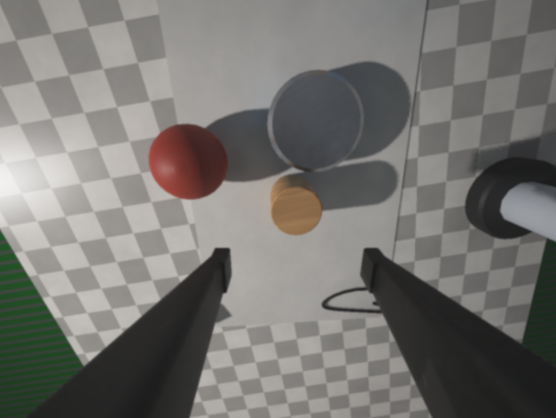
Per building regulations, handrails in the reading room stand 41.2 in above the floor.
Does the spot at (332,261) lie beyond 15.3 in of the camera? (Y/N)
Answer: N
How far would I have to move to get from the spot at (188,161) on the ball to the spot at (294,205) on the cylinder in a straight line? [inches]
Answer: About 3.7 in
